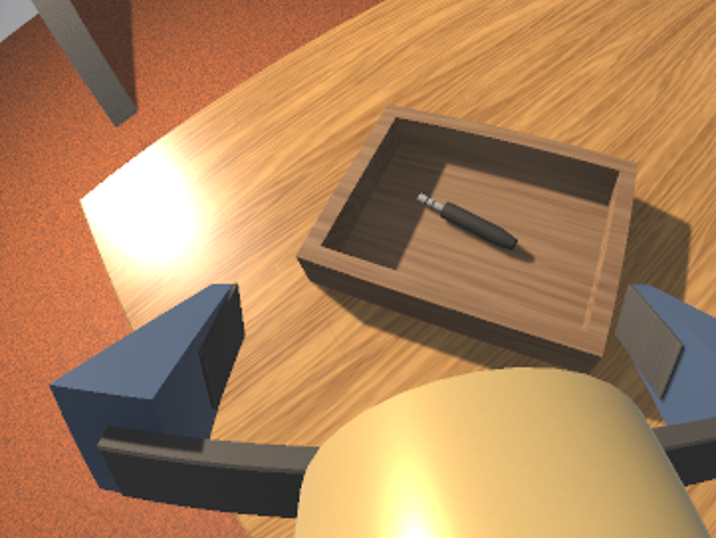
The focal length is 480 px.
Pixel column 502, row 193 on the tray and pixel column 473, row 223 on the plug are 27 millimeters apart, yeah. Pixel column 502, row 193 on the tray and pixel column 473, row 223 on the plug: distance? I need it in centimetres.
2.7 cm
